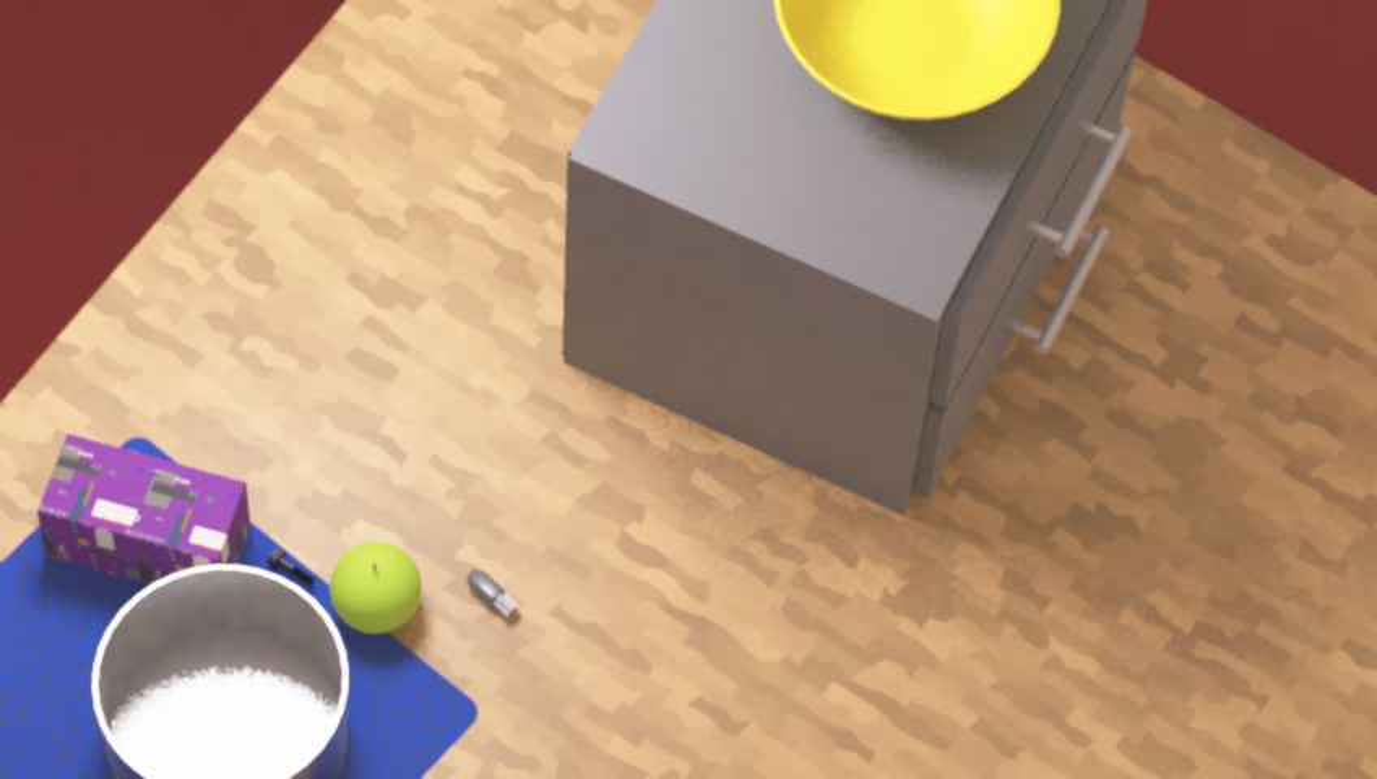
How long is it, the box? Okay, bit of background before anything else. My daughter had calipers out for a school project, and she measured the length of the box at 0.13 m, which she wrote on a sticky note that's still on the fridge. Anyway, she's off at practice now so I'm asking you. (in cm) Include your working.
Physical size ≈ 13.0 cm (as stated)
There's nothing to calculate: the length is 13.0 cm.
